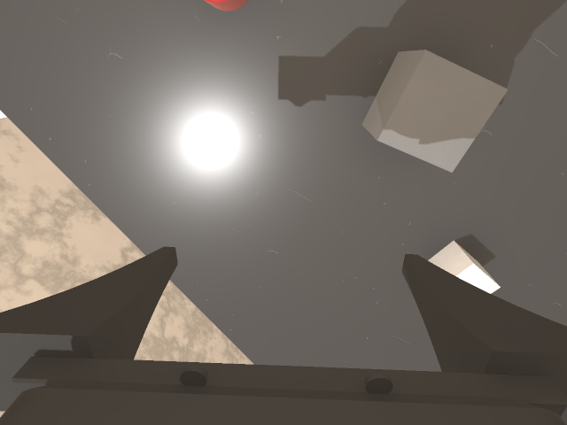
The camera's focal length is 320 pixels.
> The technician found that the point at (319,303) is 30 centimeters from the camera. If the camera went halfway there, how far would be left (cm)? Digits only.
15
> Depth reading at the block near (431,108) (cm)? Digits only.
17.3
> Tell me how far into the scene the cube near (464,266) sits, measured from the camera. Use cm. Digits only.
23.9
